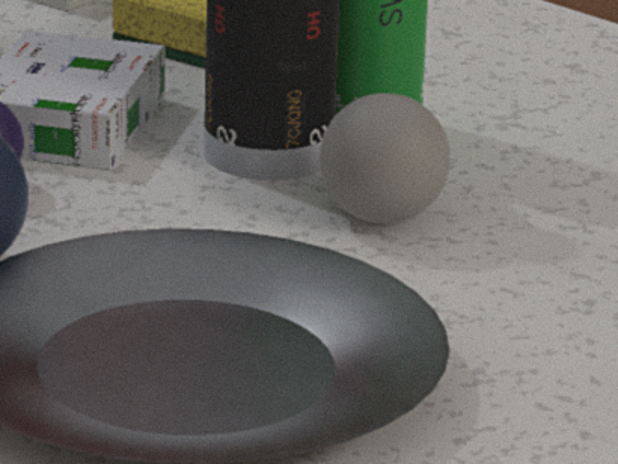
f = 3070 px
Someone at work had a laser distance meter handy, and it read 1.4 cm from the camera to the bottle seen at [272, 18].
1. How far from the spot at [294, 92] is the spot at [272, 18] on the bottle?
0.04 meters.
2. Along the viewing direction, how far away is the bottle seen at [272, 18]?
Roughly 1.37 meters. The 1.4 cm figure must have the wrong number or unit.
